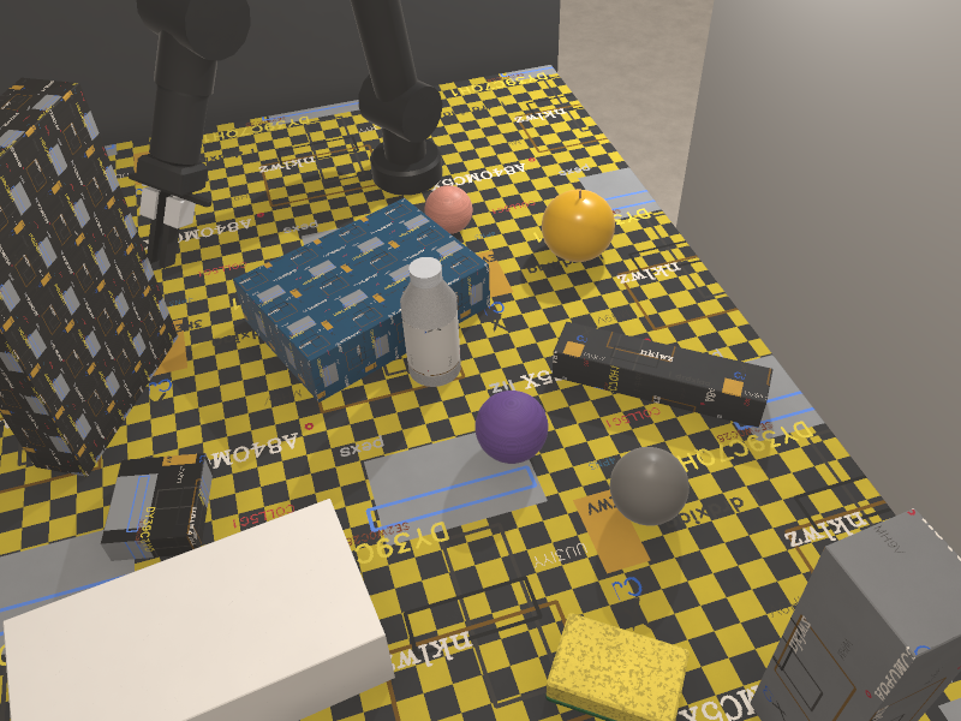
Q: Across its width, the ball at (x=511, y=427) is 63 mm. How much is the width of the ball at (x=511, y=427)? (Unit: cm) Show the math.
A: Real span ≈ 6.3 cm (as stated)
So the width is 6.3 cm.
